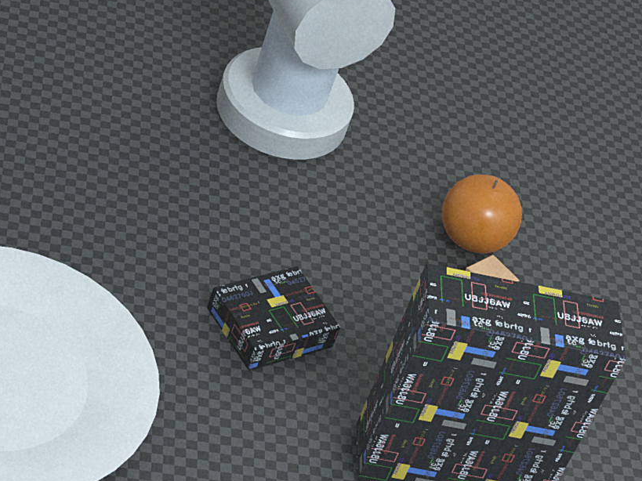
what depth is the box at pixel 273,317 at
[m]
About 1.72 meters.

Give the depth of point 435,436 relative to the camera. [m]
About 1.61 meters.

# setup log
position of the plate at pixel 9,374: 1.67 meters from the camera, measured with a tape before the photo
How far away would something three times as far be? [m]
5.01 meters.

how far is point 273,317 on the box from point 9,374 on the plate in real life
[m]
About 0.24 meters.

